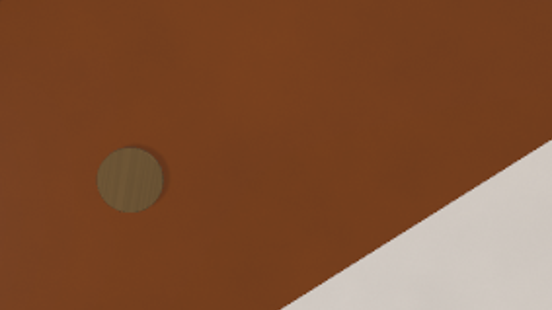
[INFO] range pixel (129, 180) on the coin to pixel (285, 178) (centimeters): 4.9
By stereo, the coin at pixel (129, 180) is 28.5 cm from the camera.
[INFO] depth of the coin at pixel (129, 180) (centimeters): 28.5
